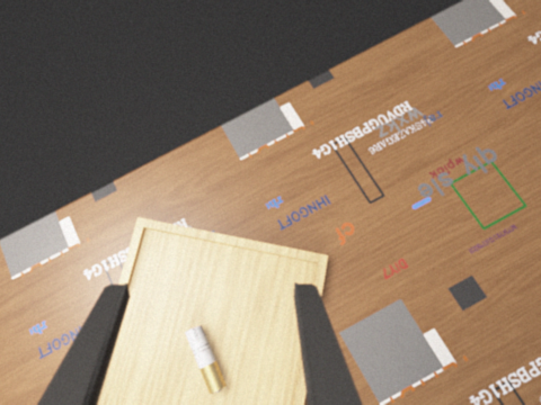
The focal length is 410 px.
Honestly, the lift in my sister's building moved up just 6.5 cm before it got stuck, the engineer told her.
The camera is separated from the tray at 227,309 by 34 cm.
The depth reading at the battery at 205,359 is 31.7 cm.
